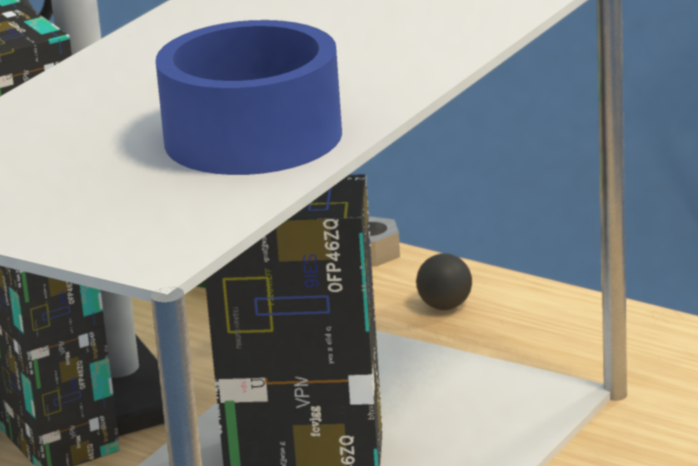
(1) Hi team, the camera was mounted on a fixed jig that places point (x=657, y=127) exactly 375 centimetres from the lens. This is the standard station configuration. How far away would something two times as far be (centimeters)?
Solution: 750
